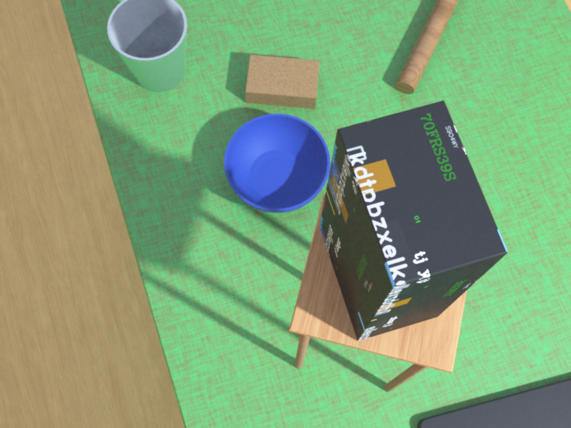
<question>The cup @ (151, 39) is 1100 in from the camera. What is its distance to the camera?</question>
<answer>Roughly 34.9 in. The 1100 in figure must have the wrong number or unit.</answer>
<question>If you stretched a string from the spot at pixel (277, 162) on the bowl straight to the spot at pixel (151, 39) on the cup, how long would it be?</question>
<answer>Around 8.7 in, point to point.</answer>
